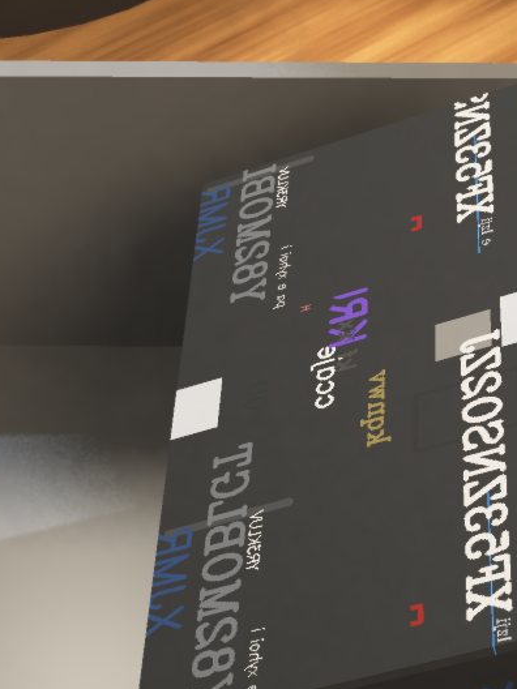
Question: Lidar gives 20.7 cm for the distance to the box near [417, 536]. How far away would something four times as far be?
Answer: 82.8 cm

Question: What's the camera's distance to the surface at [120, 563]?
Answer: 29.3 cm

